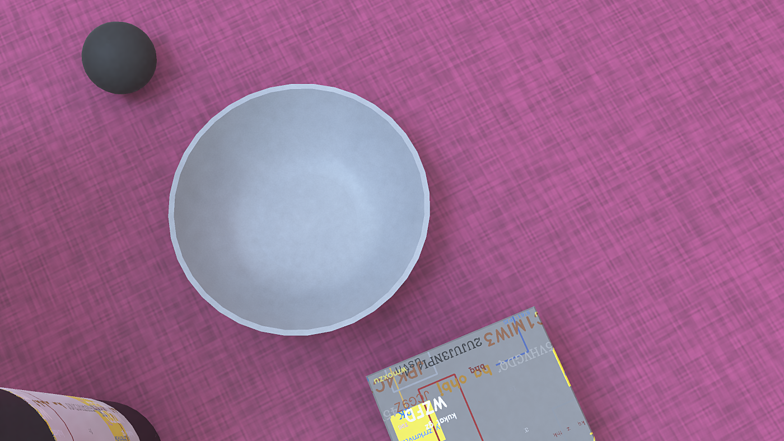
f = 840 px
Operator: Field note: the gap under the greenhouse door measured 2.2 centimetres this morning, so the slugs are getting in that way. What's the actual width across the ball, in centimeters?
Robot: 4.1 centimetres, roughly.
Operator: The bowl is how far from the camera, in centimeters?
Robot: Its depth is about 49.7 centimetres.
